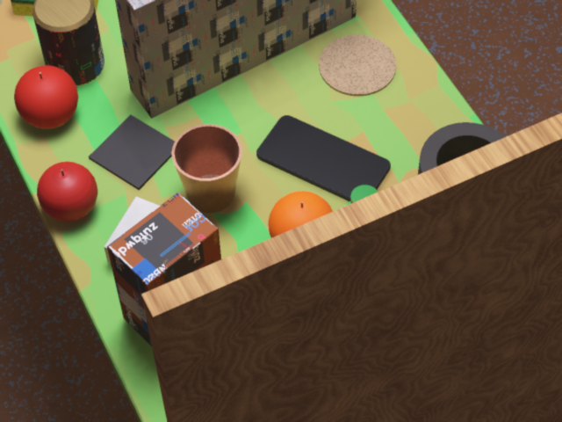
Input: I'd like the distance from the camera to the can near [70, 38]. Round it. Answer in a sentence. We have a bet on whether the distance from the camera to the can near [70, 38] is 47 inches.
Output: The distance between the lens and the can near [70, 38] is 63 inches.
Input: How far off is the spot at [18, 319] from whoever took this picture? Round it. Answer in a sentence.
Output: Measured from the camera, the spot at [18, 319] is 97 inches away.
